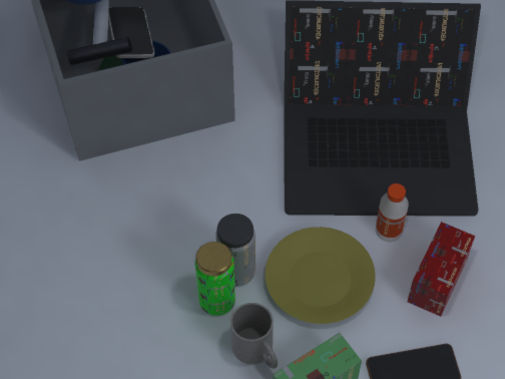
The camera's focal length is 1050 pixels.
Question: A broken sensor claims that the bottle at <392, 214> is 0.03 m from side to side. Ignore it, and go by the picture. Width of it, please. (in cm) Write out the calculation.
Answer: Depth ~ 180.2 cm
Edge pixels: (379, 210), (406, 215)
Size in pixels = sqrt((406 - 379)**2 + (215 - 210)**2) = 27 px
Real size = depth * size in pixels / focal length = 180.2 * 27 / 1050 = 4.6 cm
